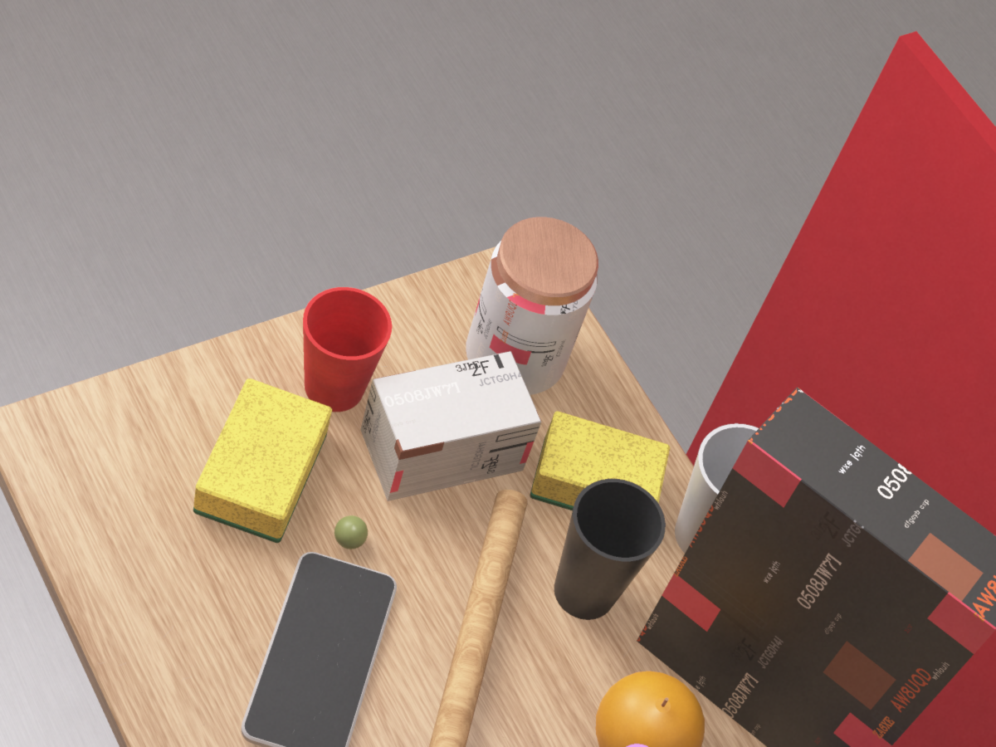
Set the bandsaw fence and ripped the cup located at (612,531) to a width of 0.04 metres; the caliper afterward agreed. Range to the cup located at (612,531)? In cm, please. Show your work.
Real size ≈ 4.0 cm (your figure)
Edges: (565, 540), (647, 560)
Size in pixels = √((647 − 565)² + (560 − 540)²) = 84 px
Focal length ≈ 1870 px
Depth = focal length × real size / size in pixels = 1870 × 4.0 / 84 = 89.0 cm
